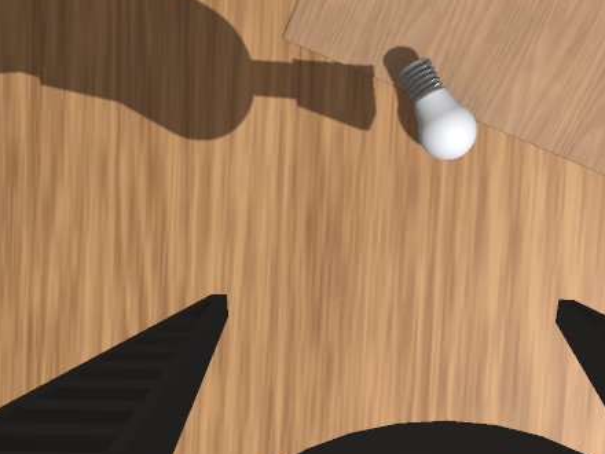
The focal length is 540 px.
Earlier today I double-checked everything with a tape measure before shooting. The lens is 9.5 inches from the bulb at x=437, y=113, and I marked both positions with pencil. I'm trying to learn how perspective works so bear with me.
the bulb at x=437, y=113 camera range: 9.5 inches
